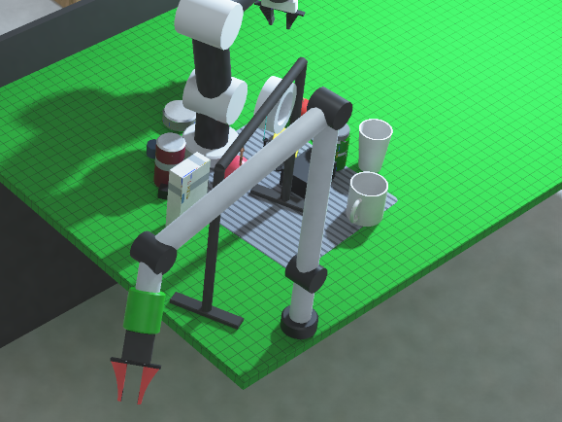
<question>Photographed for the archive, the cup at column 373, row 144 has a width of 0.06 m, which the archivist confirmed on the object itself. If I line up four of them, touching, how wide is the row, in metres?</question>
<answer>0.24</answer>
